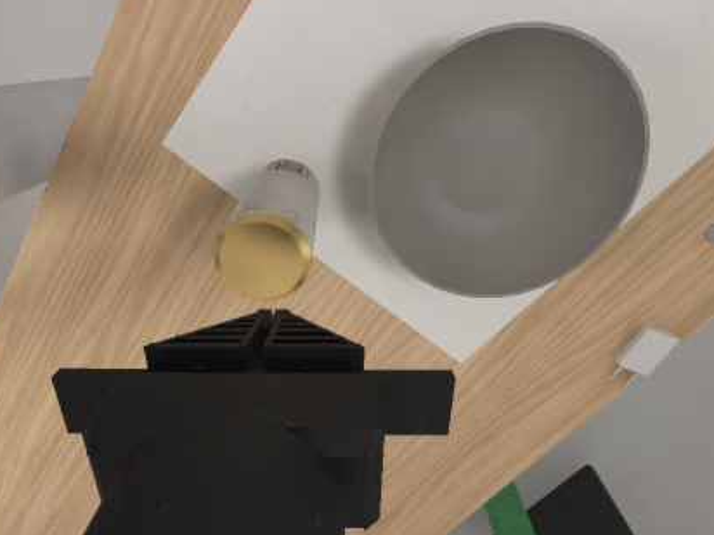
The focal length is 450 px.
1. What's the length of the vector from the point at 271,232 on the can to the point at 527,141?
221 mm
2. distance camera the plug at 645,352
426 mm
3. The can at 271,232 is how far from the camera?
233 mm
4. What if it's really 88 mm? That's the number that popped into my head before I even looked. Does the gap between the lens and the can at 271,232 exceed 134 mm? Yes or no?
Yes
